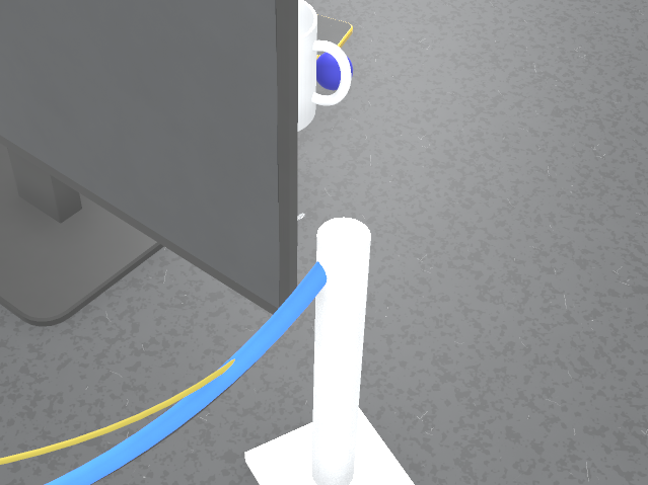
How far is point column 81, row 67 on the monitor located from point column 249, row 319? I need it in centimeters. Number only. 24.6
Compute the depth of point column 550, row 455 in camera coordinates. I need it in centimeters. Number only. 76.9
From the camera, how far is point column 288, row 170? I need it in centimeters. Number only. 64.8
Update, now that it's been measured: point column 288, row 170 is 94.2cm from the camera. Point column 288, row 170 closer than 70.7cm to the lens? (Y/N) N
